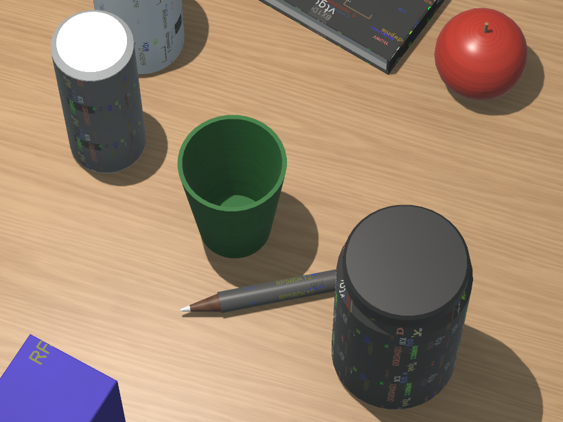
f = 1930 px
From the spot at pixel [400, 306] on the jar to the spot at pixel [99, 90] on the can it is 24.9 centimeters.
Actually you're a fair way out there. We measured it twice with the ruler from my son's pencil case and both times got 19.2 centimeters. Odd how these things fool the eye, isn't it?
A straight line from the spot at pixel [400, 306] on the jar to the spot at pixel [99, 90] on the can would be 19.2 centimeters long.
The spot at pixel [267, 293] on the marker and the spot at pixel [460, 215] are 11.4 centimeters apart.
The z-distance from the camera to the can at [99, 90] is 95.1 centimeters.
